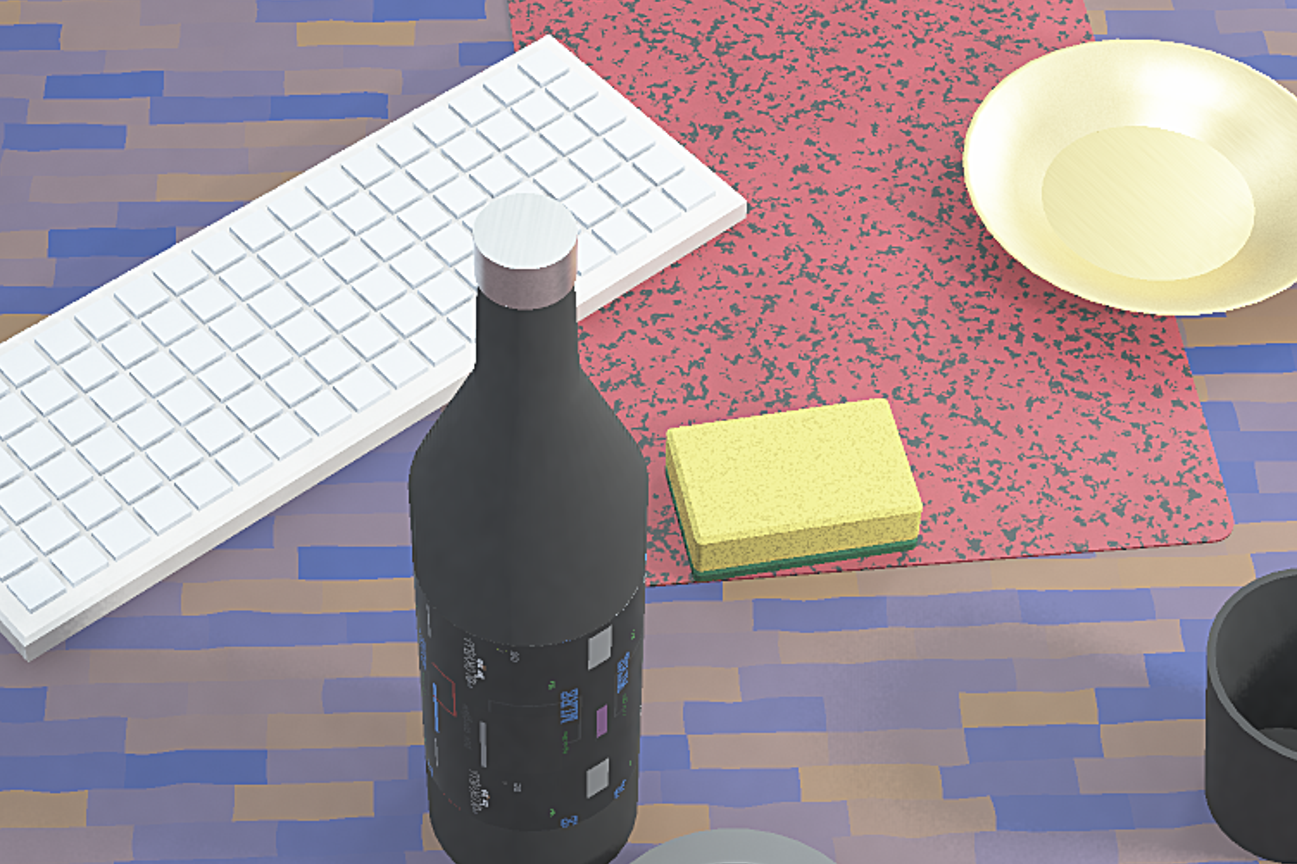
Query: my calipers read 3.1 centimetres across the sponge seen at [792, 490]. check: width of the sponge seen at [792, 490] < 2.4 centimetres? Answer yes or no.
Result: no
